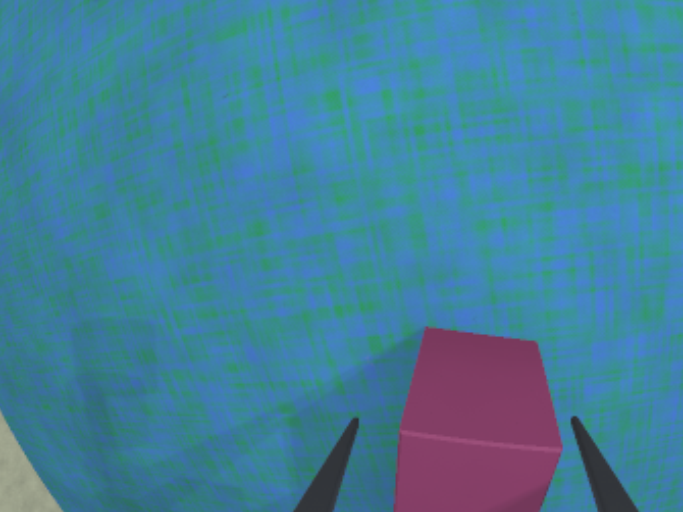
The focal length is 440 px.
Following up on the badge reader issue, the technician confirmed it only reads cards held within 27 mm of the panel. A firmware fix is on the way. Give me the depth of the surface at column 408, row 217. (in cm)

17.8 cm

